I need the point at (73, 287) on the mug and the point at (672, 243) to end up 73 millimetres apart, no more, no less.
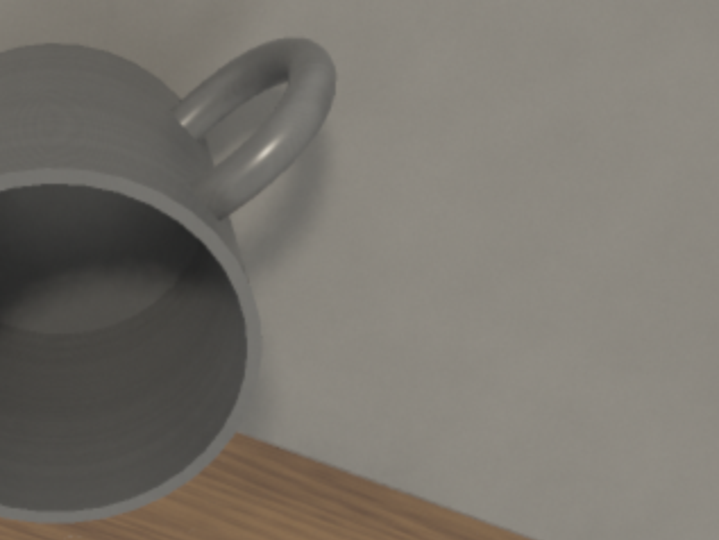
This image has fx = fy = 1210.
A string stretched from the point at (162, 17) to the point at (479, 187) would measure 97 millimetres.
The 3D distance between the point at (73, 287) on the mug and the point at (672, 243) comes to 169 millimetres.
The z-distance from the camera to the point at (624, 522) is 398 millimetres.
